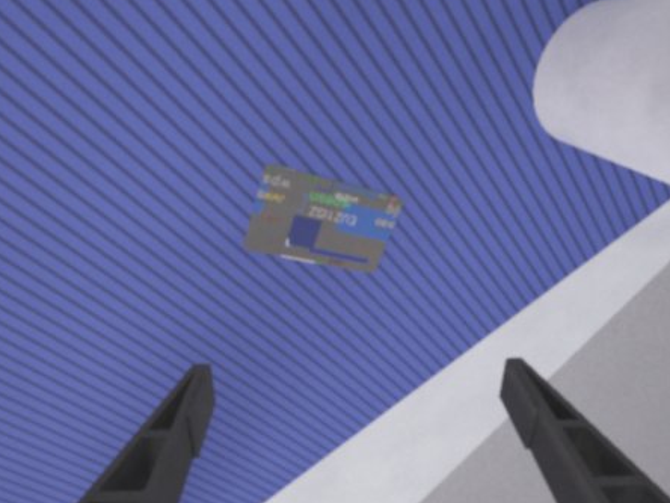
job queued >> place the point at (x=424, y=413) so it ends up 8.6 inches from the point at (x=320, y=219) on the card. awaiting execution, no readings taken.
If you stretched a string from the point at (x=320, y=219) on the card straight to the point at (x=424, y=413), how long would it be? 7.9 inches.
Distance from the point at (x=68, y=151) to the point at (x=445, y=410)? 12.8 inches.
